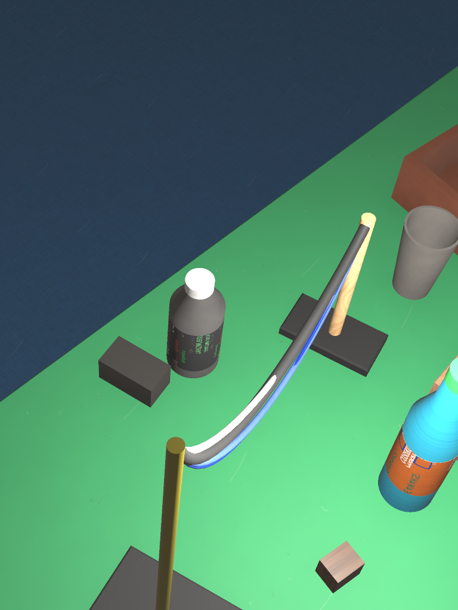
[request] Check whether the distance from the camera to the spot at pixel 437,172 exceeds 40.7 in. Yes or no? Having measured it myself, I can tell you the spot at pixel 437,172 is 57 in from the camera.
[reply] Yes.
